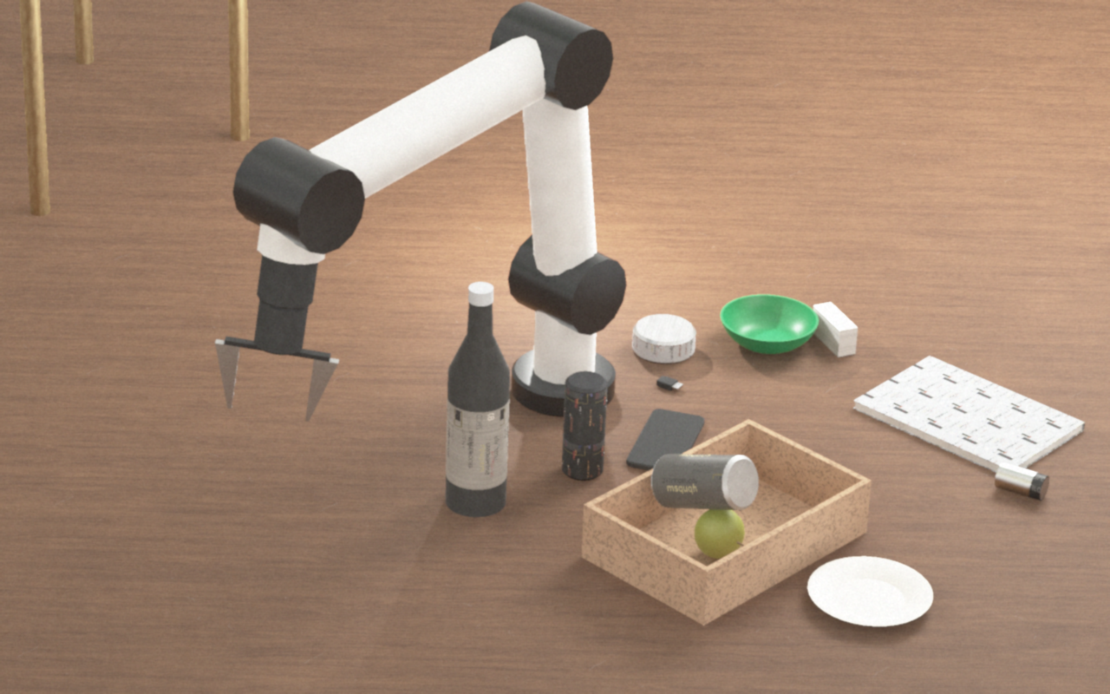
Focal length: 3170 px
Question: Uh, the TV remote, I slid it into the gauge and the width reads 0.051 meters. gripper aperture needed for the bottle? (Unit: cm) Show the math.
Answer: Depth: about 385.0 cm
Edge pixels: (448, 398), (508, 400)
Apparent size = sqrt((508 - 448)^2 + (400 - 398)^2) = 60 px
Actual size = depth * apparent size / focal length = 385.0 * 60 / 3170 = 7.3 cm
